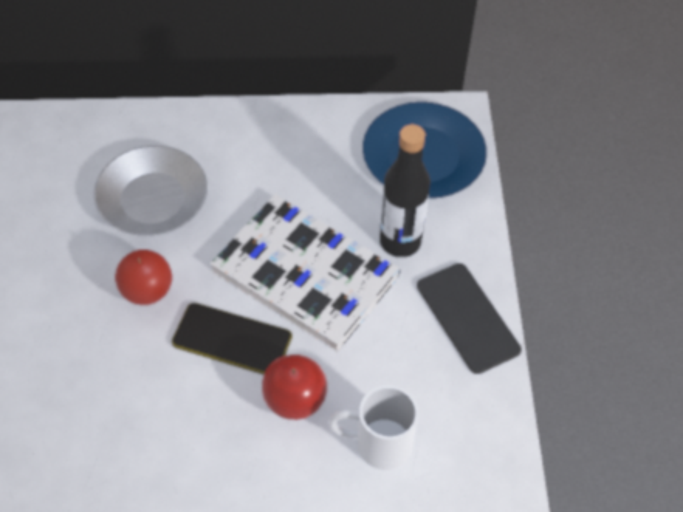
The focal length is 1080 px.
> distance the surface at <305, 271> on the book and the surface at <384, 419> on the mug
0.24 metres
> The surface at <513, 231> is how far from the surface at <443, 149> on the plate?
0.97 metres
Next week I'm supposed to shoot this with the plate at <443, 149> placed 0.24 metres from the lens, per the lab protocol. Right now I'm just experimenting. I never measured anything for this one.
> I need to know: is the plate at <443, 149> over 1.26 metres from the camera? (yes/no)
yes
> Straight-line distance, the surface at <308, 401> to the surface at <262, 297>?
0.19 metres
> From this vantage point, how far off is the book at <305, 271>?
1.47 metres
